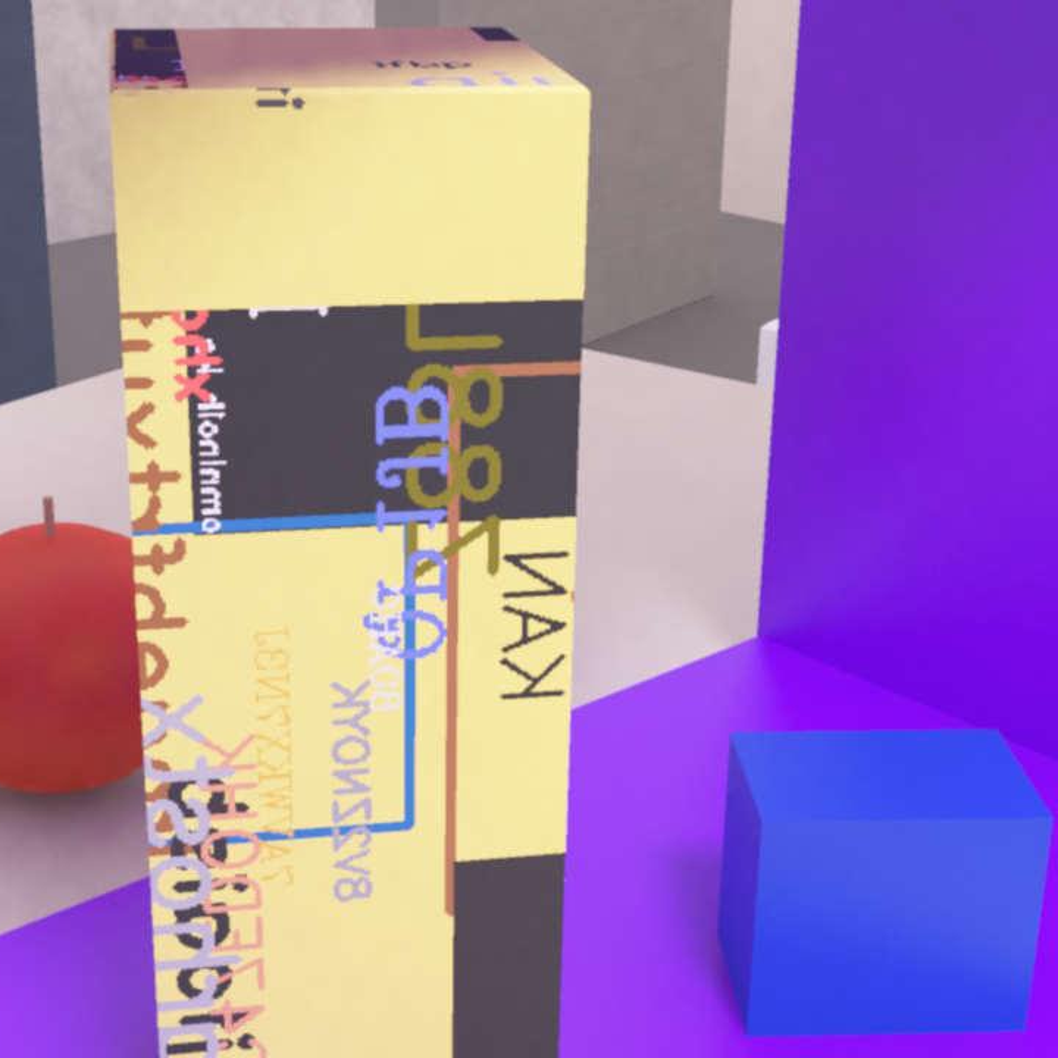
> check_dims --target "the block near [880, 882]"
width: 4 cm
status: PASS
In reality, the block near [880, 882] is 4 cm wide.
